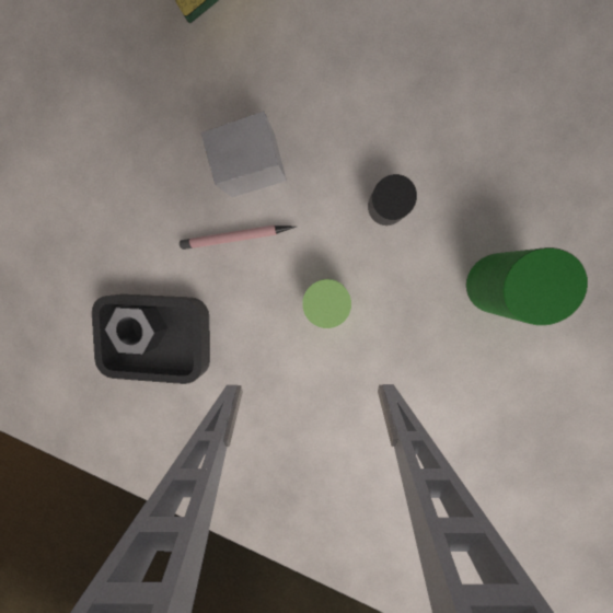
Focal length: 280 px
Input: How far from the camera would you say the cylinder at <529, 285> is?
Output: 0.175 m
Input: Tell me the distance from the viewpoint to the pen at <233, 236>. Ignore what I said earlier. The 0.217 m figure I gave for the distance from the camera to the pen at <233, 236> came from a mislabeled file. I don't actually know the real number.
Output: 0.235 m
